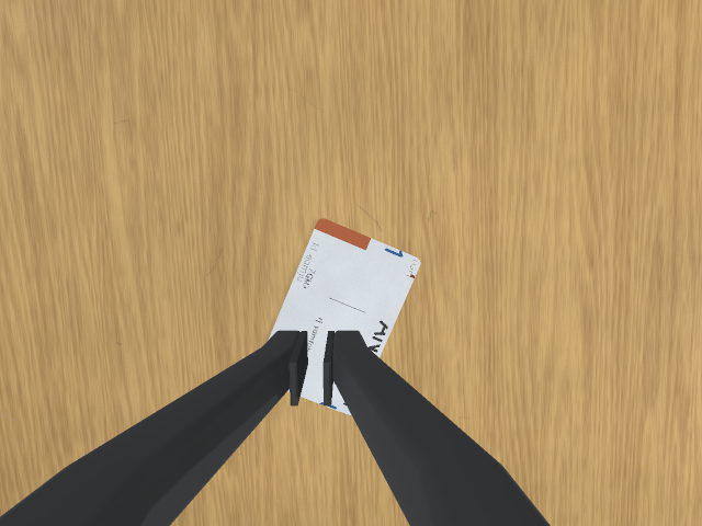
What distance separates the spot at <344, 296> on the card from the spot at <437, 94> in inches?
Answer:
The distance is about 4.1 inches.
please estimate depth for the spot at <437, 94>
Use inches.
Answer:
Roughly 7.5 inches.
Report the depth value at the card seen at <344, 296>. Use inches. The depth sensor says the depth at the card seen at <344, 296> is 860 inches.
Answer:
I think there's been a mix-up: it looks like 7.8 inches, not 860 inches.
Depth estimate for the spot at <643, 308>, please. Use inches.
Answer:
That's 8.1 inches.
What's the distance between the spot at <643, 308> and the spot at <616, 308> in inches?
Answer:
approx 0.5 inches
